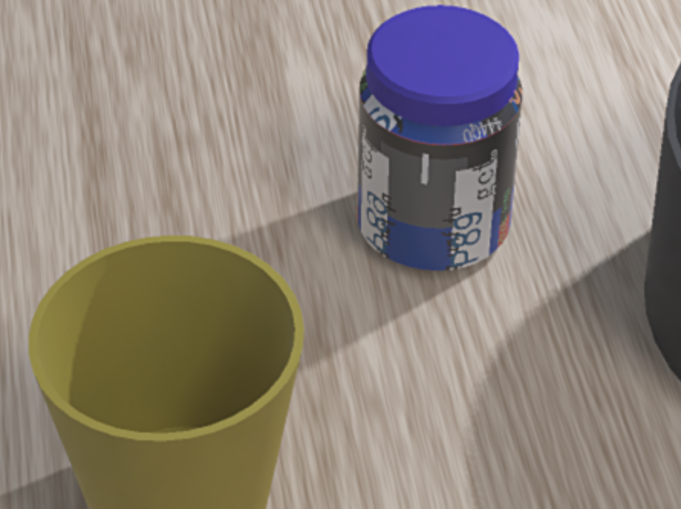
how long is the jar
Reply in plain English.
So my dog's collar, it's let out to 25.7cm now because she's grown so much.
Estimated 10.6cm.
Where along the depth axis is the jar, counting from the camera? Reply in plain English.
Roughly 73.7cm from the viewpoint.
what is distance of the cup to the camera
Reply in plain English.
The cup sits about 70.9cm away.
